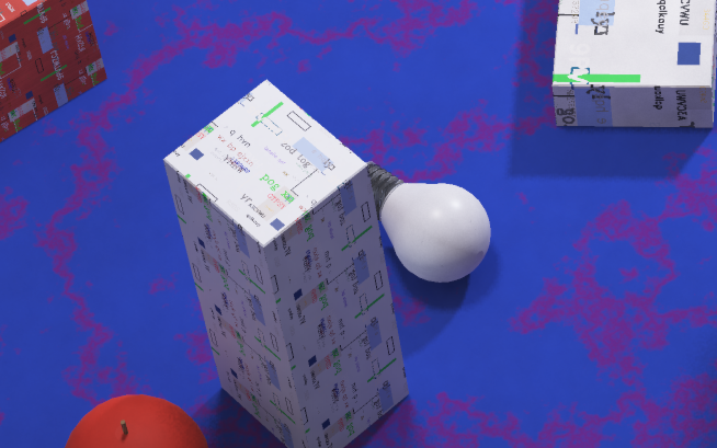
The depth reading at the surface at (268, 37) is 2.12 meters.
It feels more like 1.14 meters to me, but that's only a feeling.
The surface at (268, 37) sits 2.12 meters from the camera.
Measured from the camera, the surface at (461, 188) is 1.99 meters away.
